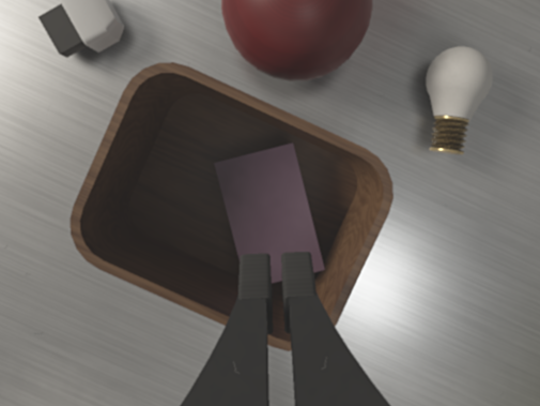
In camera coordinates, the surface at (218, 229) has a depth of 253 mm.
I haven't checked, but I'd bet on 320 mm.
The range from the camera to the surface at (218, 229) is 253 mm.
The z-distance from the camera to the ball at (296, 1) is 181 mm.
